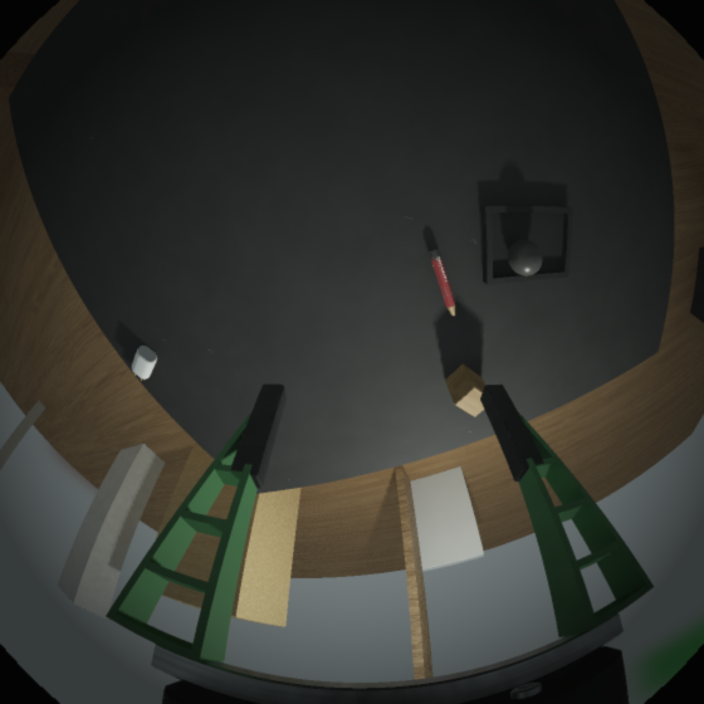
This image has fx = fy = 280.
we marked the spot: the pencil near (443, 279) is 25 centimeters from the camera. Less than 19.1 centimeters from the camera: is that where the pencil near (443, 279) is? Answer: No.
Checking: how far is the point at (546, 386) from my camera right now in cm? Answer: It's 33.7 centimeters away.
